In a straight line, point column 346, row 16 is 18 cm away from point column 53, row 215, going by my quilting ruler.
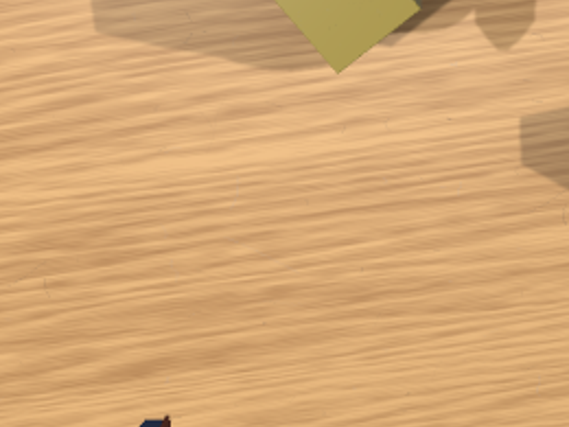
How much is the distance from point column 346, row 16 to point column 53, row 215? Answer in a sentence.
It comes to 18 cm.
